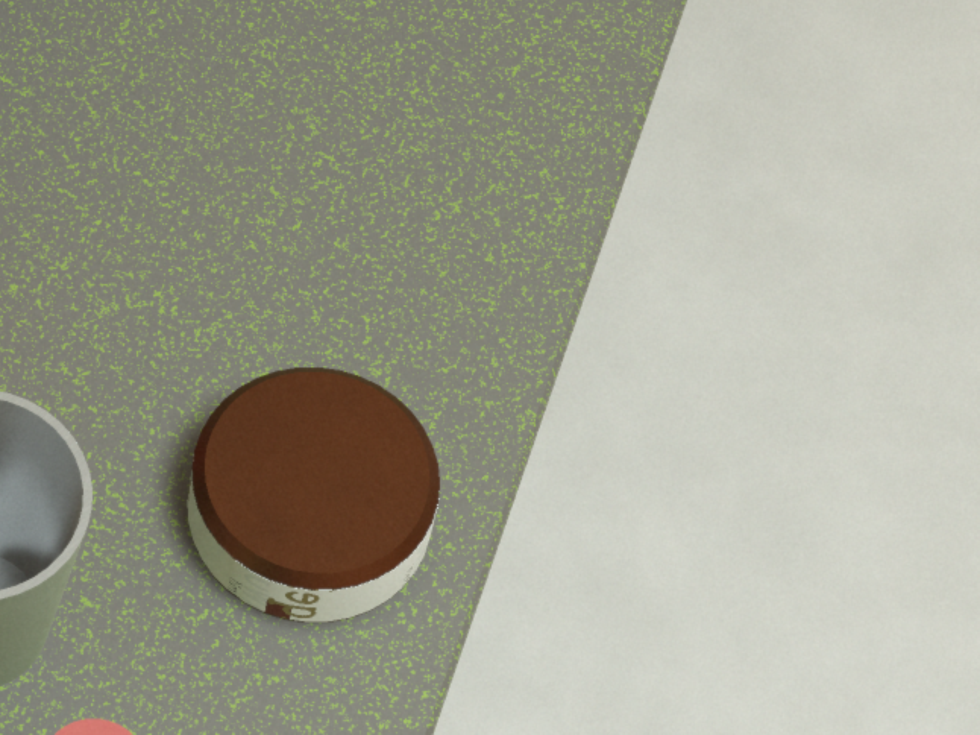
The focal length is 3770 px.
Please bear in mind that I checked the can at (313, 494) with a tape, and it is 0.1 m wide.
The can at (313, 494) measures 0.1 m across.
